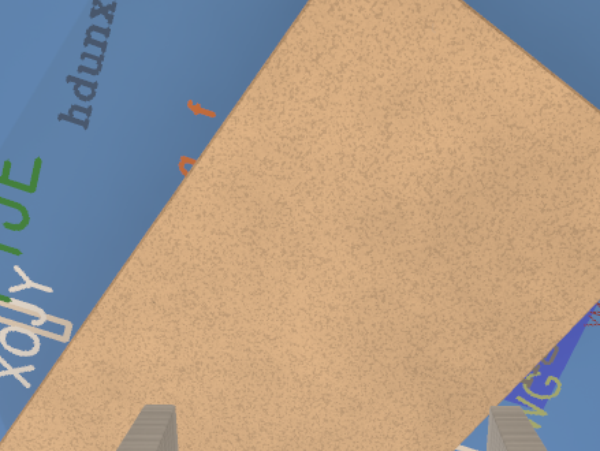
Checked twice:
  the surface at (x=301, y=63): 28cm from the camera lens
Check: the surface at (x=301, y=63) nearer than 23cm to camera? No
